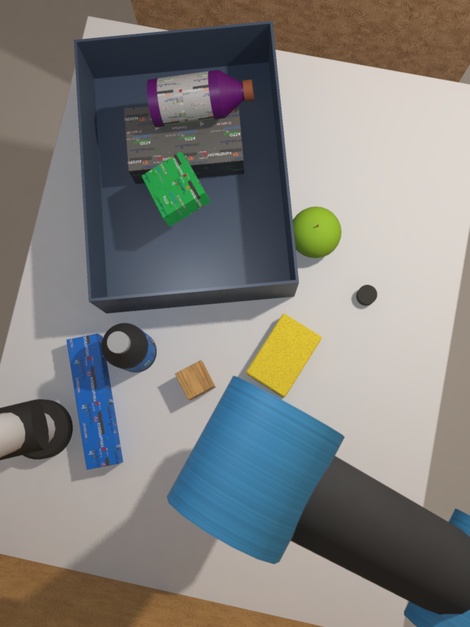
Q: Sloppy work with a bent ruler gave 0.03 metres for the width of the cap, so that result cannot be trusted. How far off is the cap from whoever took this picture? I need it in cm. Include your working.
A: Physical size ~ 2.8 cm
Opposite edges: (359, 289), (374, 300)
Apparent size = sqrt((374 - 359)**2 + (300 - 289)**2) = 19 px
Focal length ~ 710 px
Depth = focal length * physical size / apparent size = 710 * 2.8 / 19 = 104.6 cm
